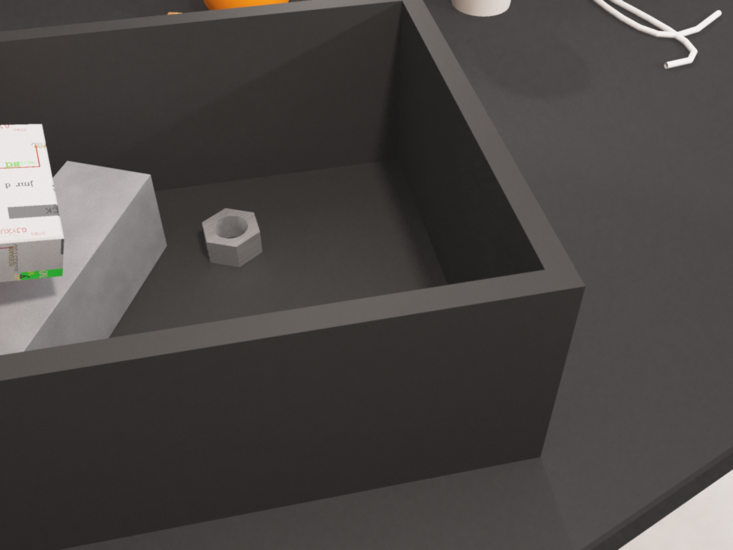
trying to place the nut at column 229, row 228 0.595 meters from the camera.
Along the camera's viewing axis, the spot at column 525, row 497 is 0.392 meters out.
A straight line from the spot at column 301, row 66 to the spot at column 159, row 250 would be 0.142 meters long.
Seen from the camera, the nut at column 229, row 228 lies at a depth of 0.514 meters.
